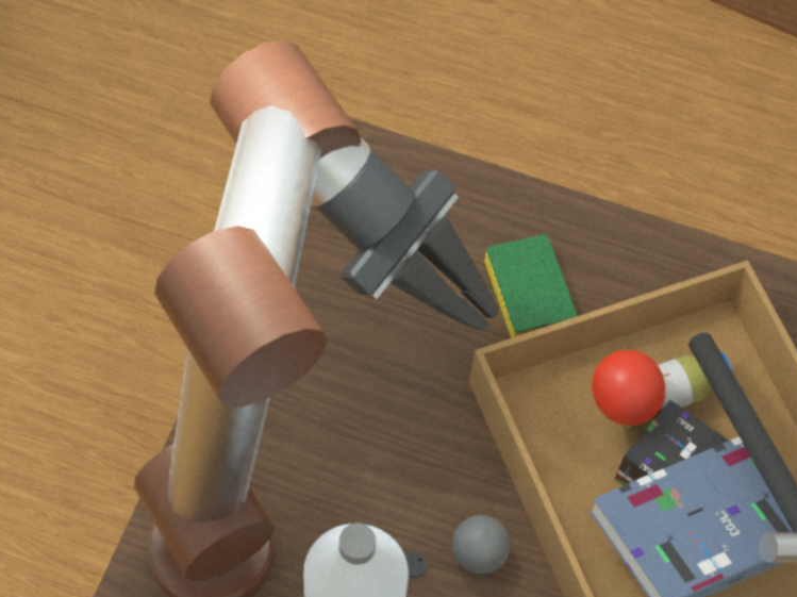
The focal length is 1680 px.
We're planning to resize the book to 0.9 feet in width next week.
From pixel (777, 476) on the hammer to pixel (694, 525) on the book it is 0.3 feet.
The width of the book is 0.5 feet.
